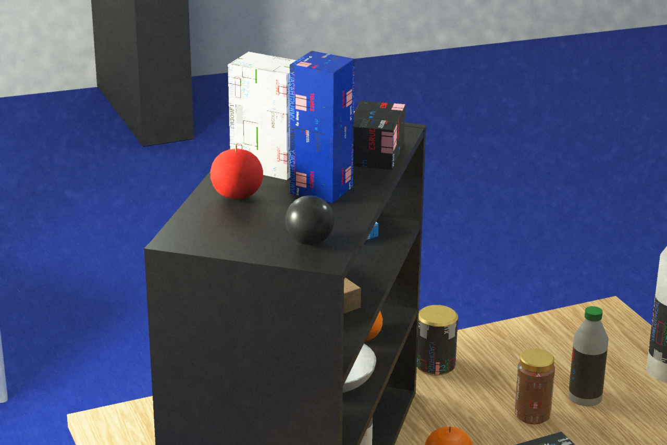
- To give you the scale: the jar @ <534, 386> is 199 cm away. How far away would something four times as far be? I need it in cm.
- 796 cm.
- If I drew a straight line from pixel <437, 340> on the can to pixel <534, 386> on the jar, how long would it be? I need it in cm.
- 18 cm.
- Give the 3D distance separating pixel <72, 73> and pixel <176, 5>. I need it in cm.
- 65 cm.
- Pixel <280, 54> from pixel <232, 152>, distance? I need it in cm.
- 301 cm.
